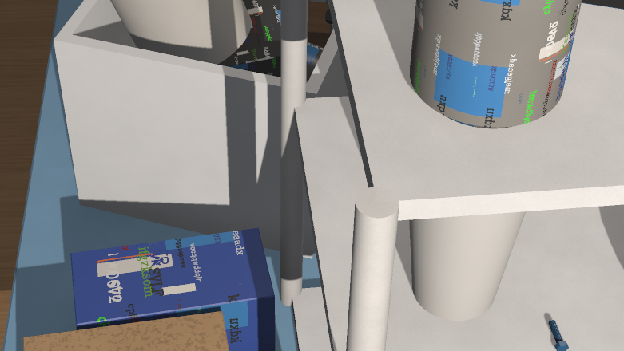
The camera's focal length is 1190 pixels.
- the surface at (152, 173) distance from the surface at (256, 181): 3.4 in
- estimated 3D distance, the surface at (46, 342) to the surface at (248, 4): 13.4 in
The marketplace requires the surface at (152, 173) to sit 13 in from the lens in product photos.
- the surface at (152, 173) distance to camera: 36.8 in
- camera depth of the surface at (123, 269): 33 in
